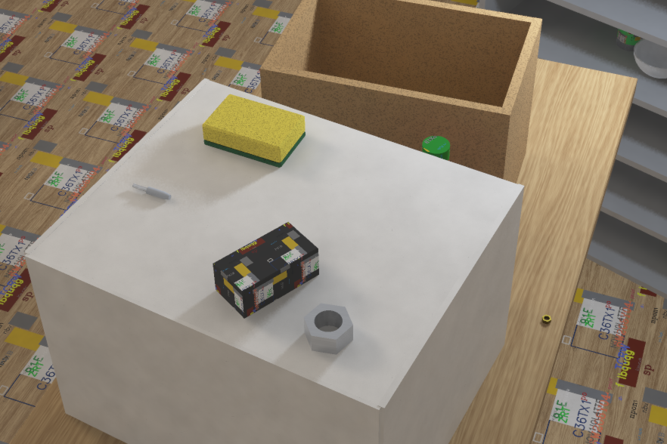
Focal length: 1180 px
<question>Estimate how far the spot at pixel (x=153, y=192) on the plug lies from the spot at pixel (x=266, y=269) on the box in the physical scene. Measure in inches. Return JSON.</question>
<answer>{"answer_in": 7.3}</answer>
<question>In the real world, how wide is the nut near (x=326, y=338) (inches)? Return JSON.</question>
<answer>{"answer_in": 1.7}</answer>
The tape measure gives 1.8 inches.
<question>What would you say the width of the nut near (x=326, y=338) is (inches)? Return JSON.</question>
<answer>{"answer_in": 1.8}</answer>
